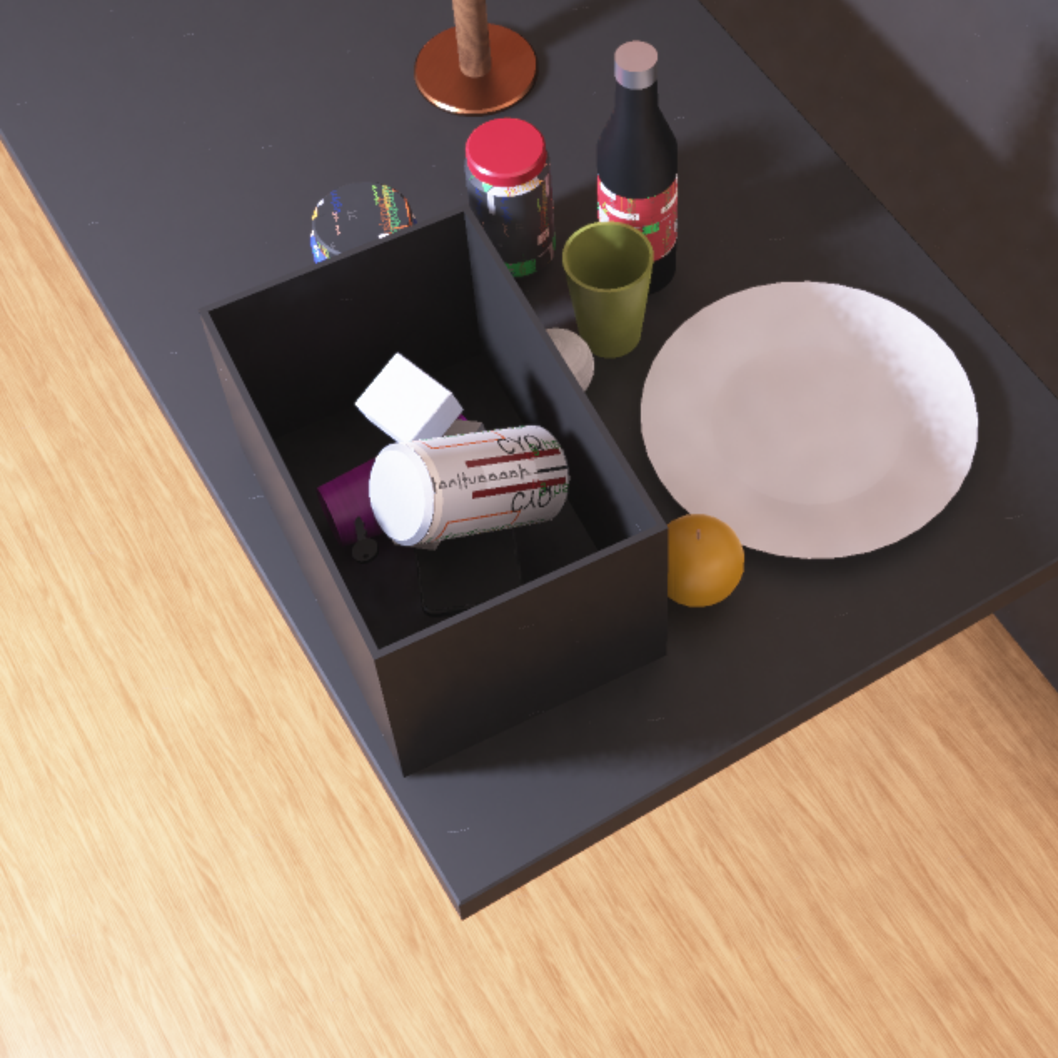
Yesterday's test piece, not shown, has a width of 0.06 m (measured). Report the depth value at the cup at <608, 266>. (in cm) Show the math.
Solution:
Real span: about 5.8 cm
Endpoints: (569, 290), (648, 290)
Span in pixels = 648 - 569 = 79 px
Focal length: about 1980 px
Depth = focal length * real span / span in pixels = 1980 * 5.8 / 79 = 145.4 cm
